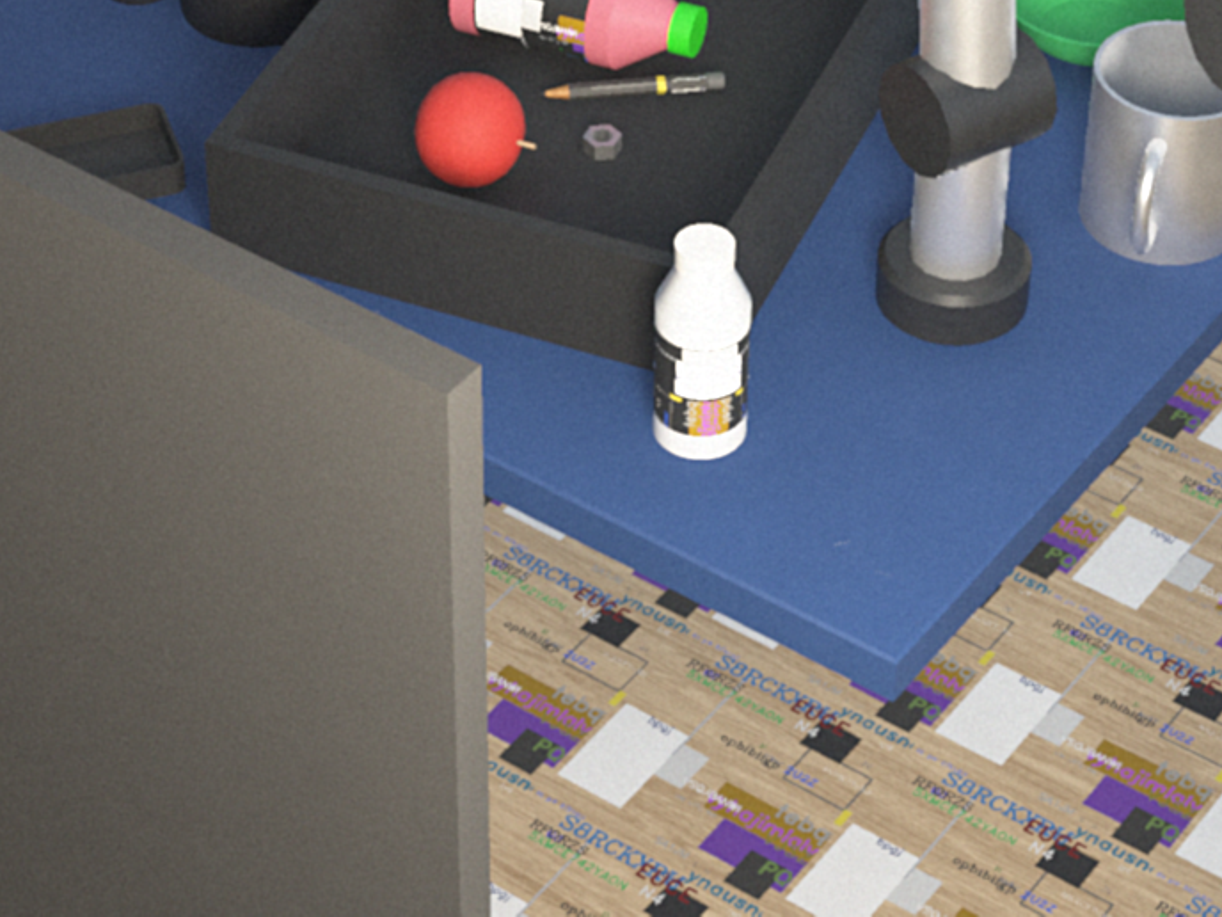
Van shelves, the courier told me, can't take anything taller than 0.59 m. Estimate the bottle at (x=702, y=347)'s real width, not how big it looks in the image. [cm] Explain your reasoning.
Depth ≈ 191.1 cm
Opposite edges: (654, 339), (748, 343)
Span in pixels = √((748 - 654)² + (343 - 339)²) = 94 px
Focal length ≈ 3750 px
Actual span = depth × span in pixels / focal length = 191.1 × 94 / 3750 = 4.8 cm
